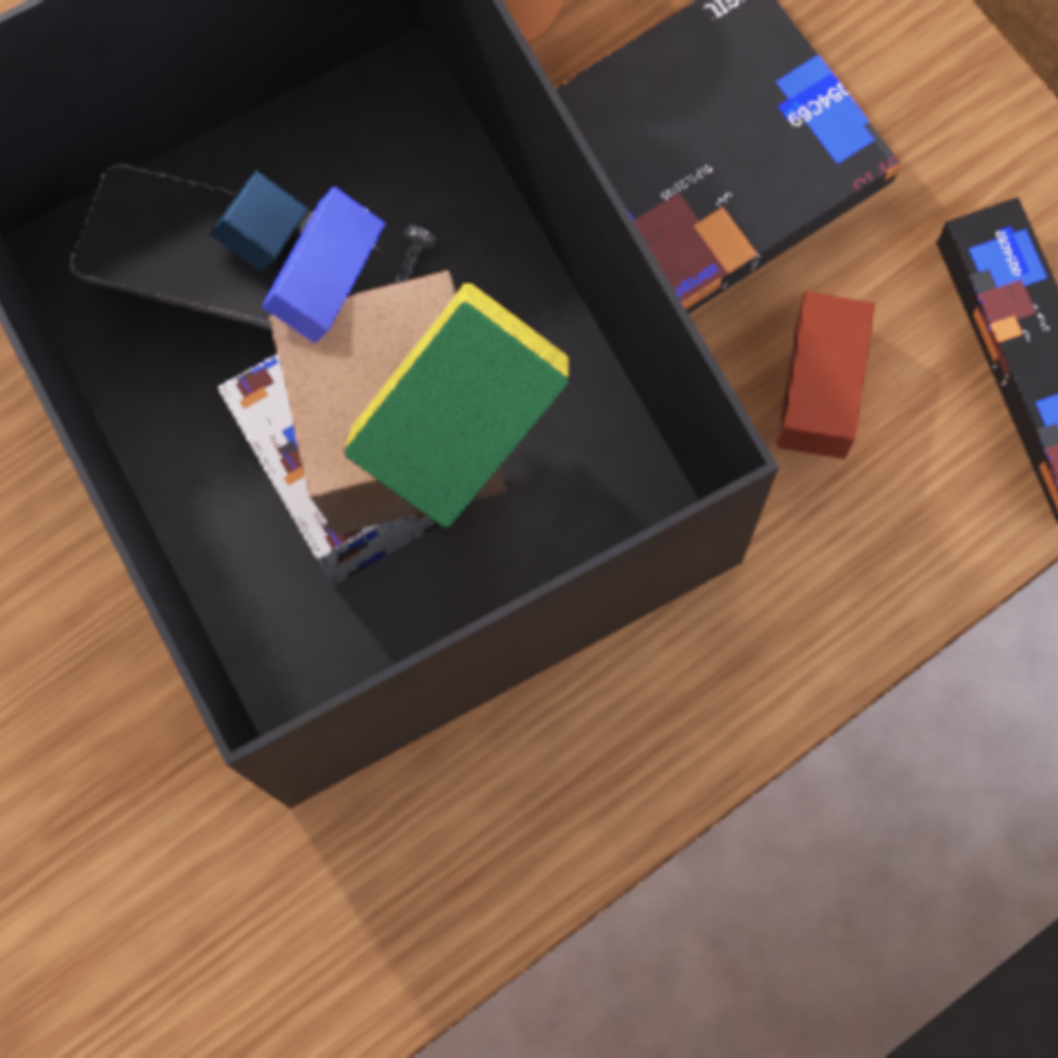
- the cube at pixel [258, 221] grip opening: 1.4 inches
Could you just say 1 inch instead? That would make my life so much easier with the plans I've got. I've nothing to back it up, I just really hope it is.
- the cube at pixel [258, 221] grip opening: 1.4 inches
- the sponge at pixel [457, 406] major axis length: 4.1 inches
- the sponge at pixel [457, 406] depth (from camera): 39.3 inches
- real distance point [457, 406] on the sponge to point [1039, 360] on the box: 15.2 inches
